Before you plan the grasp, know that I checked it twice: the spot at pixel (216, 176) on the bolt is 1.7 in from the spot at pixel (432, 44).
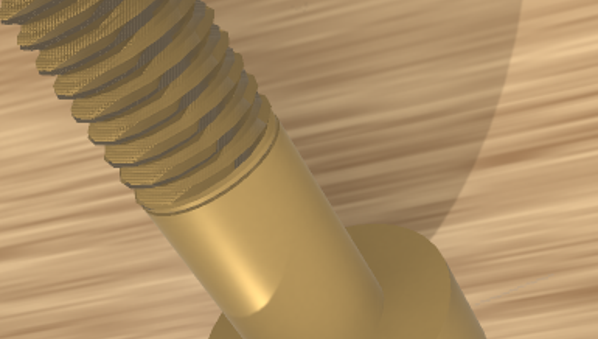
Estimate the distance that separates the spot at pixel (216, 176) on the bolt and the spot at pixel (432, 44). It's 1.7 in.
